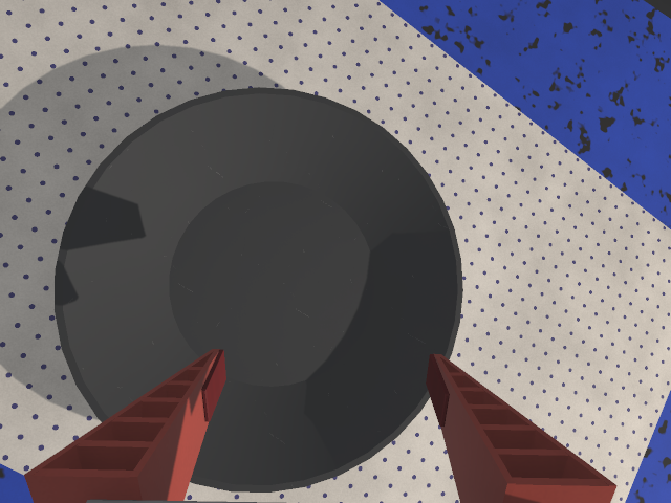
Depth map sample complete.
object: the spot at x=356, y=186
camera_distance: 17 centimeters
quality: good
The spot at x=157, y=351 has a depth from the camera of 15 centimeters.
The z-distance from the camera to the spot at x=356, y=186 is 17 centimeters.
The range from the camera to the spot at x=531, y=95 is 20 centimeters.
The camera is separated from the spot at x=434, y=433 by 18 centimeters.
